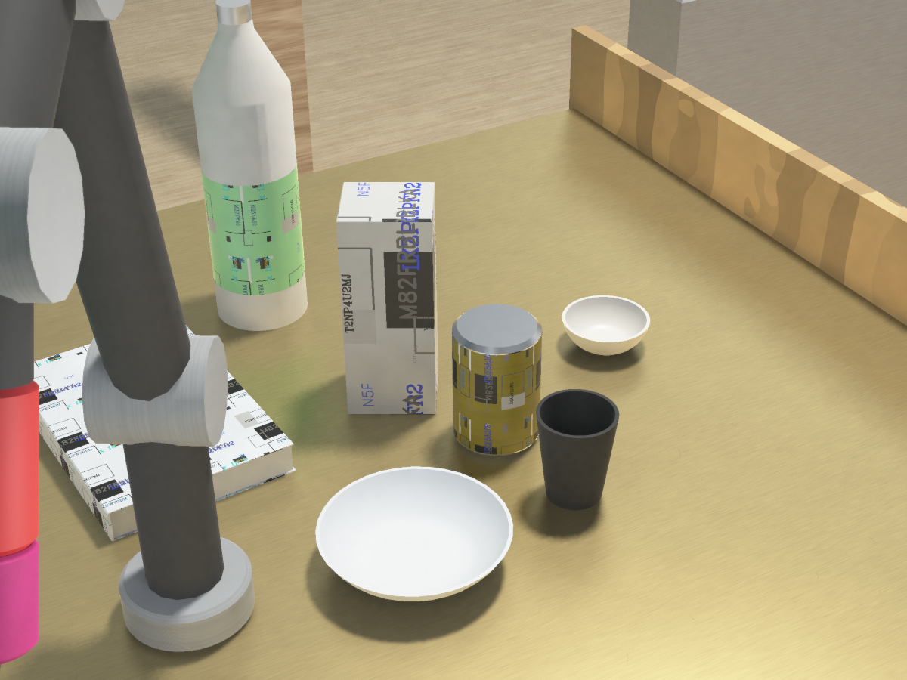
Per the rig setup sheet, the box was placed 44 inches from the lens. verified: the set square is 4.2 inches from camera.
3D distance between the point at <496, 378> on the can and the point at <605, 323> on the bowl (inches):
9
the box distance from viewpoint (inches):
44
